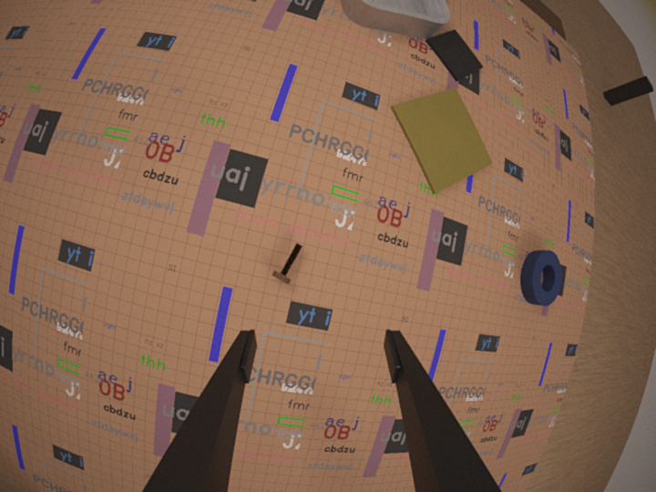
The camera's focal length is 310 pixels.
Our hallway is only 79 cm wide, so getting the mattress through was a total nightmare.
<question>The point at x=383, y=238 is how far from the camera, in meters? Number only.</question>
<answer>0.265</answer>
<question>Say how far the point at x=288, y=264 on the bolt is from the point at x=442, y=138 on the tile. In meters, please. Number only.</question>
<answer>0.192</answer>
